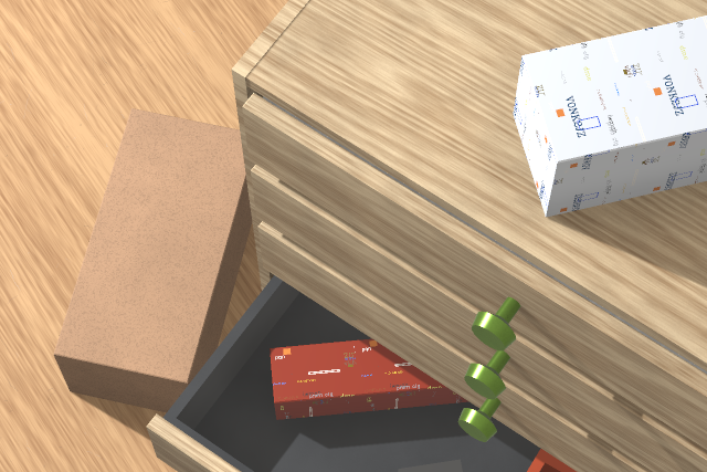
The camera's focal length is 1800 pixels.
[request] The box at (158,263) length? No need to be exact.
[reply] 24 cm end to end.
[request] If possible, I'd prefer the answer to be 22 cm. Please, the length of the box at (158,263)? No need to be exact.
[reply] 24 cm, roughly.
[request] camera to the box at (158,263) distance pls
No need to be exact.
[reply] 143 cm.
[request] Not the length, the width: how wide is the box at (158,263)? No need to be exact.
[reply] The box at (158,263): about 12 cm.
